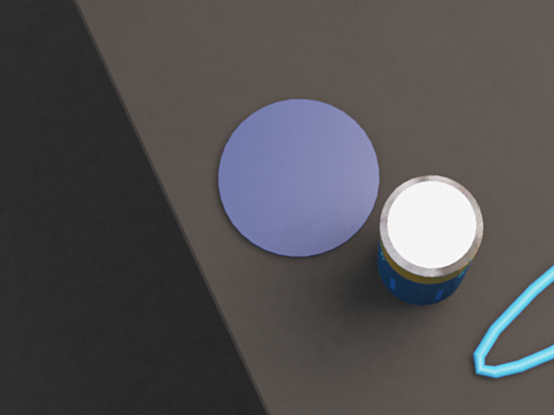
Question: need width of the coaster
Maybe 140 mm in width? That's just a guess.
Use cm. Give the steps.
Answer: Distance ≈ 91.3 cm
Edge pixels: (219, 178), (378, 178)
Apparent size = 378 - 219 = 159 px
Focal length ≈ 1500 px
True size = distance × apparent size / focal length = 91.3 × 159 / 1500 = 9.7 cm
